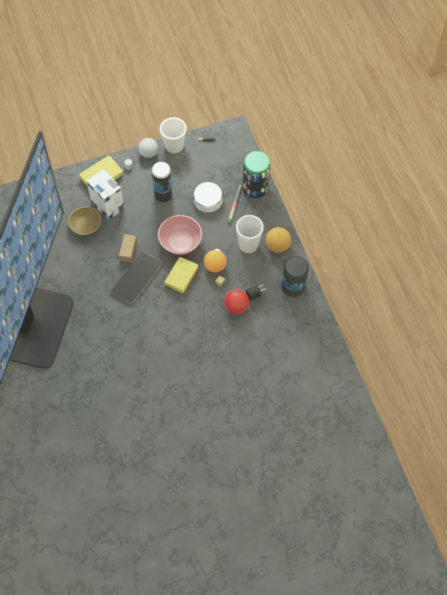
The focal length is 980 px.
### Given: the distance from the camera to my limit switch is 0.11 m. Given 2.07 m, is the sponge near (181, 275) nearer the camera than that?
no

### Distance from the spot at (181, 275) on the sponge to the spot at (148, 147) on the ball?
My estimate is 0.42 m.

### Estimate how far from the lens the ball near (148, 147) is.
About 2.84 m.

